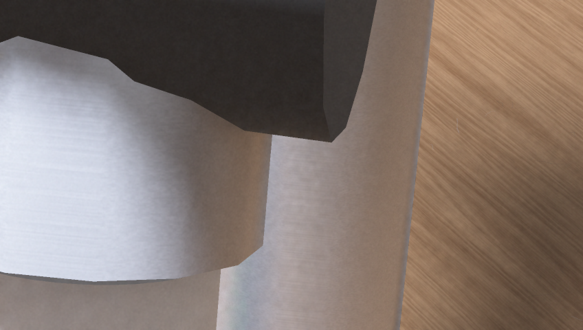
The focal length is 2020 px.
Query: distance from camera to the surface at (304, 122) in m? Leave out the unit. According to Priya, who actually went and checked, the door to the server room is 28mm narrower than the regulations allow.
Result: 0.353
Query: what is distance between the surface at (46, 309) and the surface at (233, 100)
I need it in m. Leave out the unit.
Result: 0.052
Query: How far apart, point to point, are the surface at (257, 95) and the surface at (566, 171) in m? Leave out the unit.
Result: 0.847
